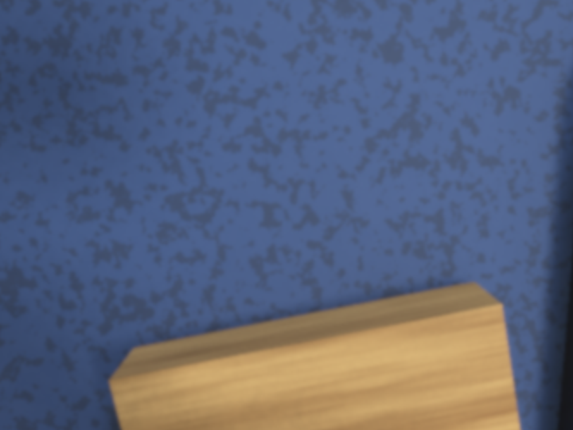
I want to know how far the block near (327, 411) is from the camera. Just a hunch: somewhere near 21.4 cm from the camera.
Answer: Around 12.5 cm.
